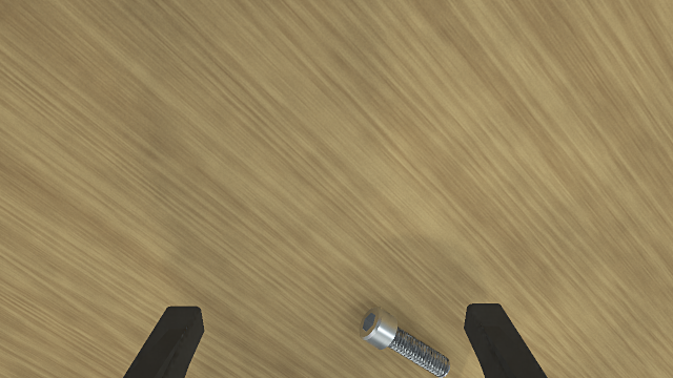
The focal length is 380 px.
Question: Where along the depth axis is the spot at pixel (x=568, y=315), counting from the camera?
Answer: approx. 20.8 centimetres

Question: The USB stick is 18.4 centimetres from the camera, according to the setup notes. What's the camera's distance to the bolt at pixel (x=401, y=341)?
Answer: approx. 19.6 centimetres

